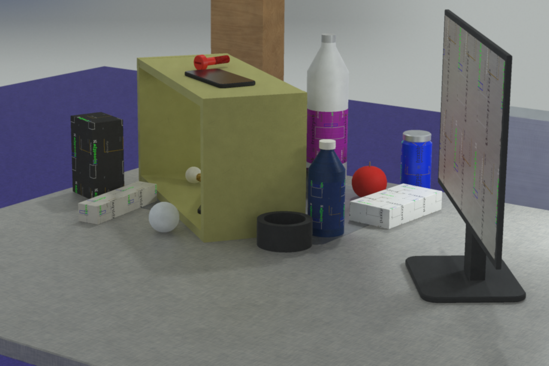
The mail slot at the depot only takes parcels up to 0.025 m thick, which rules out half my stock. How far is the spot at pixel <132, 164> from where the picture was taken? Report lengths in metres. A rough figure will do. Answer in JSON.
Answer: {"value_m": 6.4}
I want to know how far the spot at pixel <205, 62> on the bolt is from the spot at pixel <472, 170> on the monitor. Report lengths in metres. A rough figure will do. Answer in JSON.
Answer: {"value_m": 0.7}
